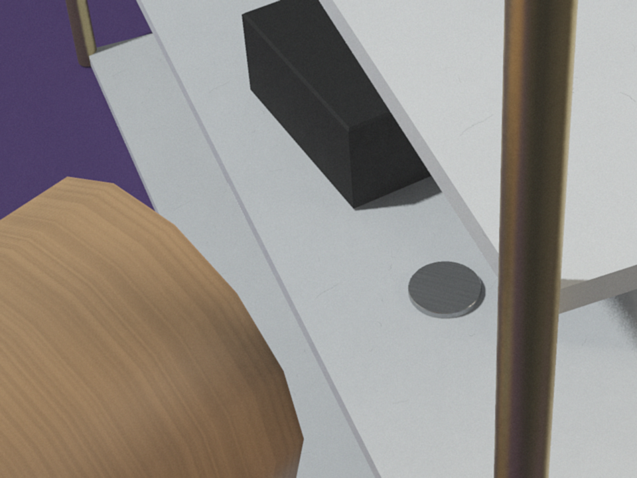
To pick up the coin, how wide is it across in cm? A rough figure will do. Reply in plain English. The coin measures 2 cm across.
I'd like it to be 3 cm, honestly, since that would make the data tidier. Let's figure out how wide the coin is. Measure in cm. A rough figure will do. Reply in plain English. Width-wise, the coin comes in at 2 cm.
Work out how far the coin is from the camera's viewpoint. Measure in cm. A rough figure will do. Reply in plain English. The range from the camera to the coin is 43 cm.
